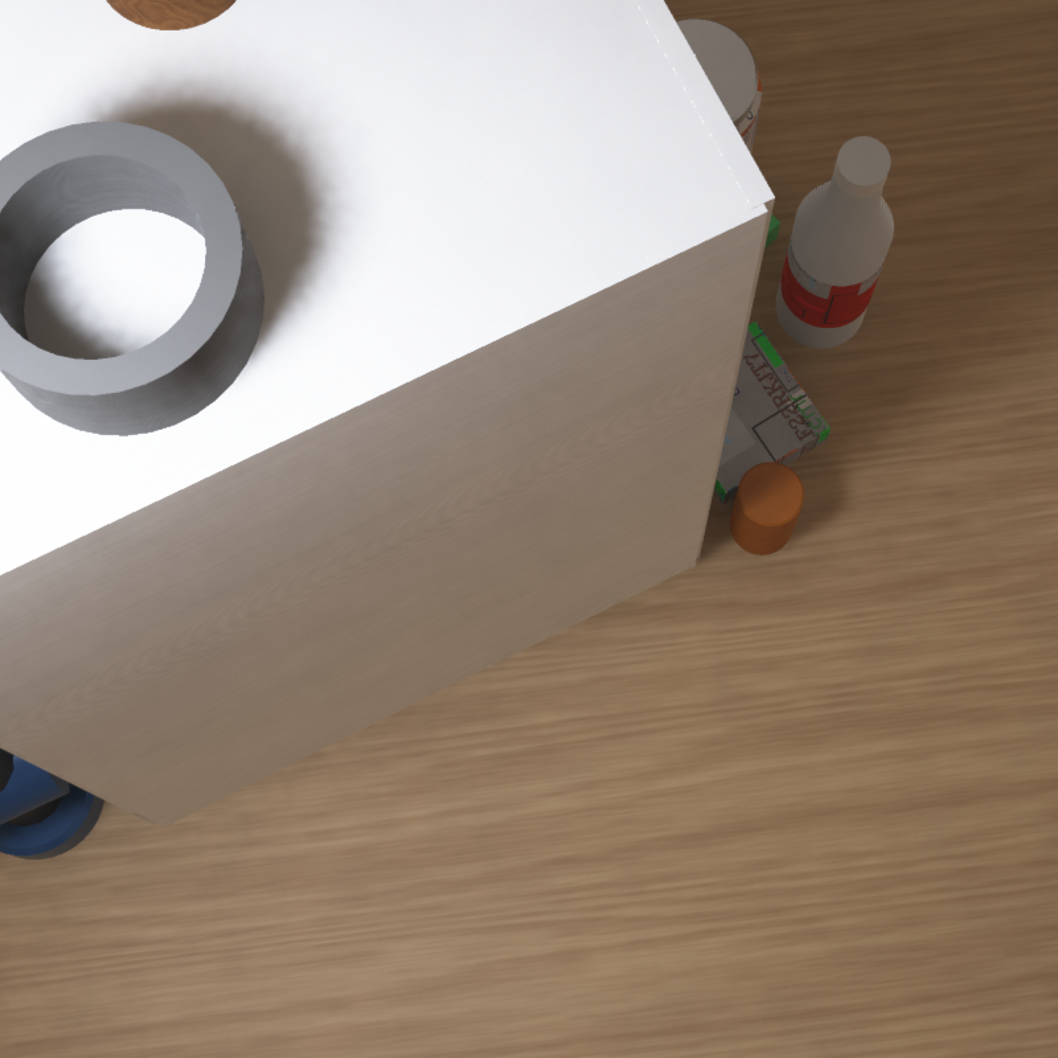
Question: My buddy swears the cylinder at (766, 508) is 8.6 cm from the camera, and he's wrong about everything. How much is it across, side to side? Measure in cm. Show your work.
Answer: Depth: about 124.5 cm
Edges: (735, 498), (797, 519)
Apparent size = sqrt((797 - 735)^2 + (519 - 498)^2) = 65 px
Focal length: about 2030 px
Physical size = depth * apparent size / focal length = 124.5 * 65 / 2030 = 4.0 cm
